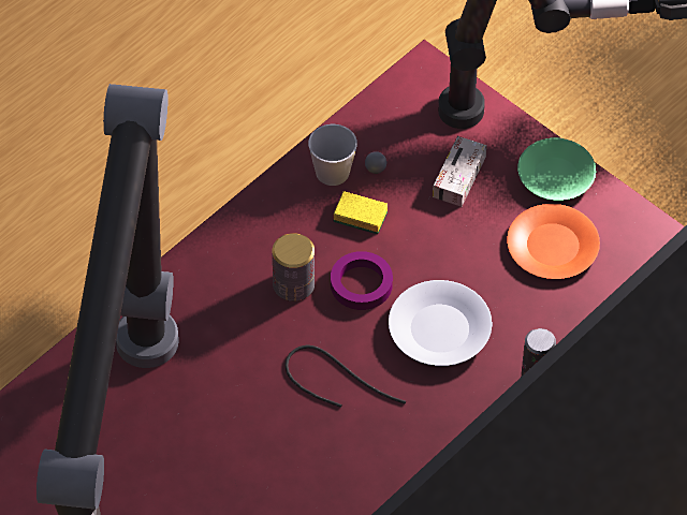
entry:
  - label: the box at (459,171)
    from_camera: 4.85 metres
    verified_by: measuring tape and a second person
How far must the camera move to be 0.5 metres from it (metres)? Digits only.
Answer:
4.35
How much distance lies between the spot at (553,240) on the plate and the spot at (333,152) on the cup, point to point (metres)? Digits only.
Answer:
0.4
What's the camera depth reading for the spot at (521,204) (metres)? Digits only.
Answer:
4.85
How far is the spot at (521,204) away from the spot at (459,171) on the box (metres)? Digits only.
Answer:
0.11
